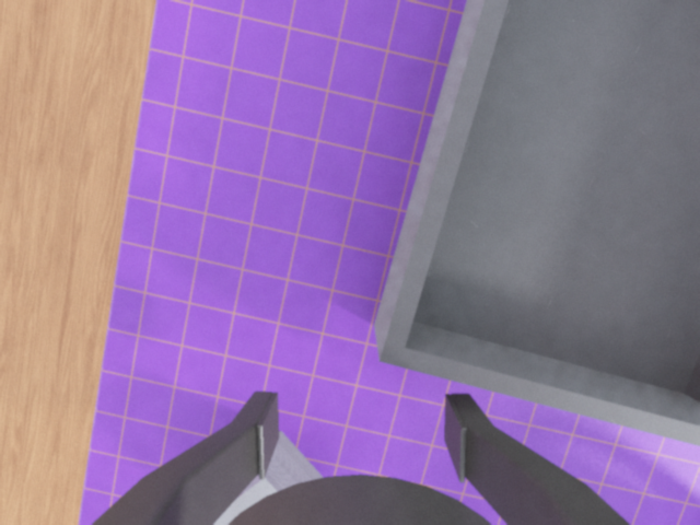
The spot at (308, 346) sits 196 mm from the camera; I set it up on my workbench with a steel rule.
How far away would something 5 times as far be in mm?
980 mm
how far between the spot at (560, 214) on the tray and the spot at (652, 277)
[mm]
55 mm
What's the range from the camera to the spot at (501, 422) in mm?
199 mm
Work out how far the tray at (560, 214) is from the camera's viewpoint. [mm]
182 mm
